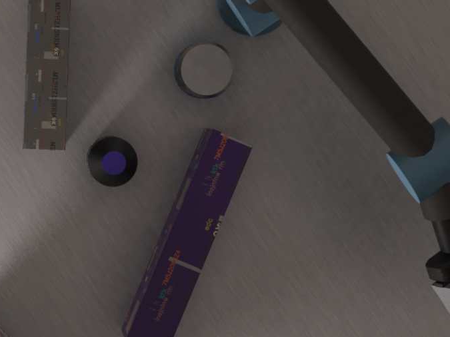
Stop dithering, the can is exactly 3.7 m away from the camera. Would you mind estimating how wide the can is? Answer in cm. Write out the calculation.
Depth ≈ 370.0 cm (your figure)
Edge pixels: (174, 69), (234, 69)
Span in pixels = 234 - 174 = 60 px
Focal length ≈ 2830 px
Actual span = depth × span in pixels / focal length = 370.0 × 60 / 2830 = 7.8 cm
